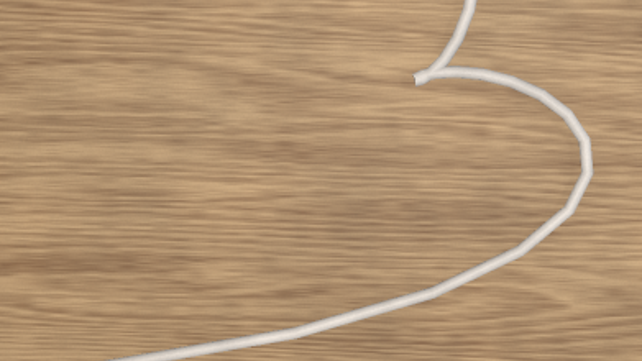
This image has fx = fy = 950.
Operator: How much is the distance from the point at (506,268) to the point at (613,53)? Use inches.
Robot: around 4.2in
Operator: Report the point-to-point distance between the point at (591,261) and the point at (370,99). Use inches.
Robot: around 4.9in
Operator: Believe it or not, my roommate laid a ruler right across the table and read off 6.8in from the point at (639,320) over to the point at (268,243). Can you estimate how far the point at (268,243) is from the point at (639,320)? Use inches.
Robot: 6.8in
